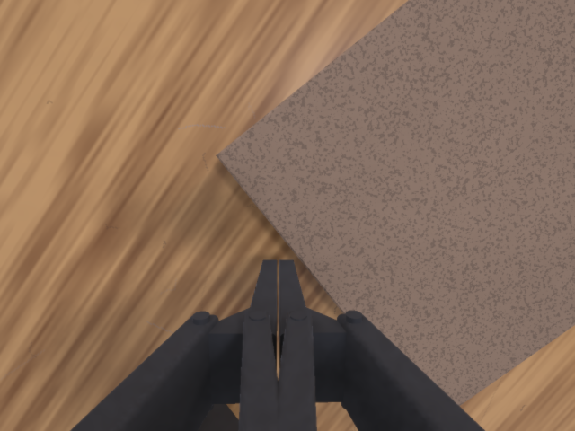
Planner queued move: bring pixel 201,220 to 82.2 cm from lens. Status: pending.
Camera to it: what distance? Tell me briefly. Roughly 15.6 cm from the viewpoint.
